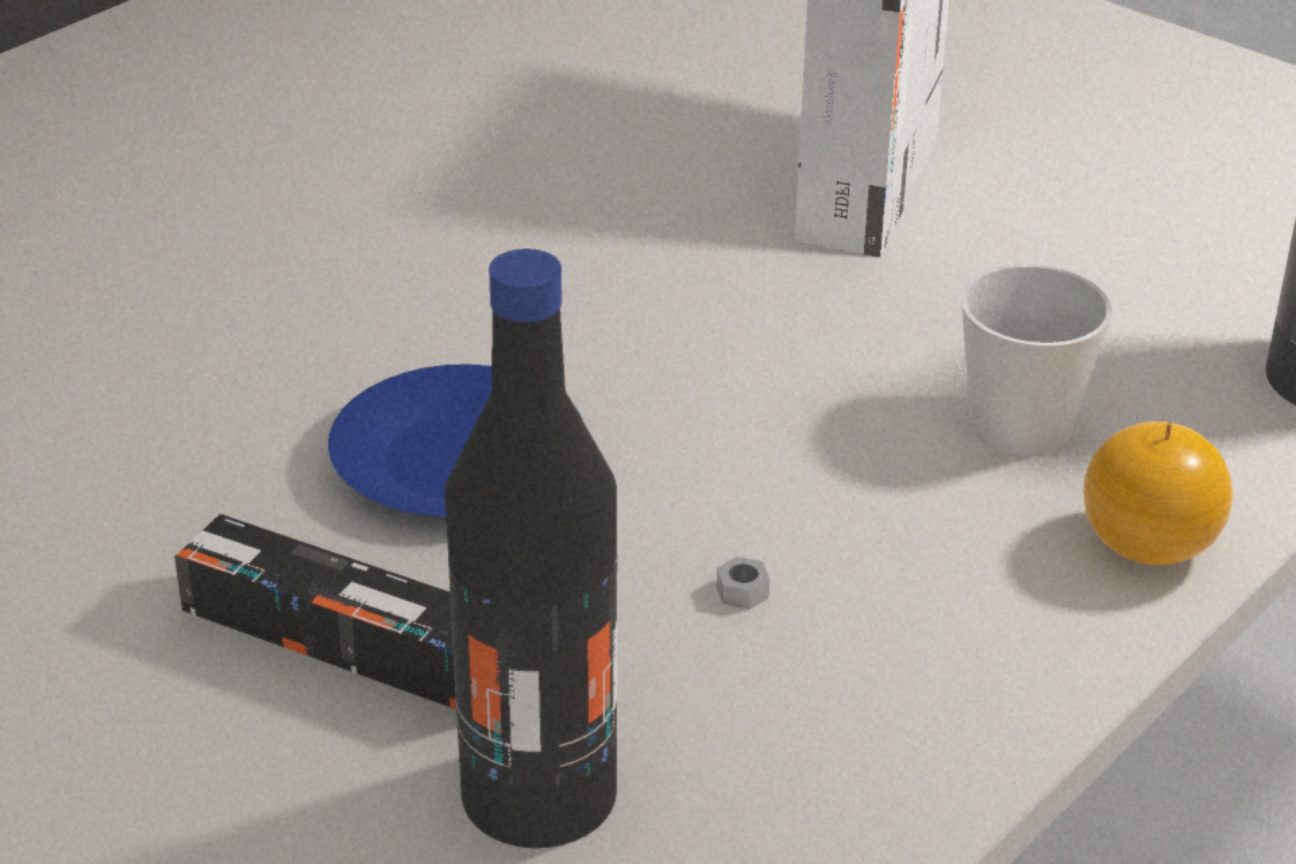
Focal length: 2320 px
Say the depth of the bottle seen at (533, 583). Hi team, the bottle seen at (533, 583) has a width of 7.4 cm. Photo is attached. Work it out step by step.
Physical size ≈ 7.4 cm (from the question)
Endpoints: (448, 548), (616, 548)
Apparent size = 616 - 448 = 168 px
Depth = focal length * physical size / apparent size = 2320 * 7.4 / 168 = 102.2 cm
